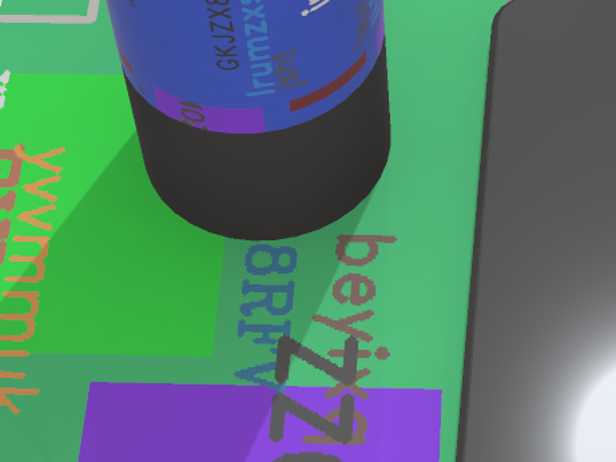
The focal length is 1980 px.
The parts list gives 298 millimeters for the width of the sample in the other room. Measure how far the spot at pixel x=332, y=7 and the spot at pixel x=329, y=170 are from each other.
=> 51 millimeters.
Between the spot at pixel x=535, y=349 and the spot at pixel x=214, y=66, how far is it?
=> 93 millimeters.
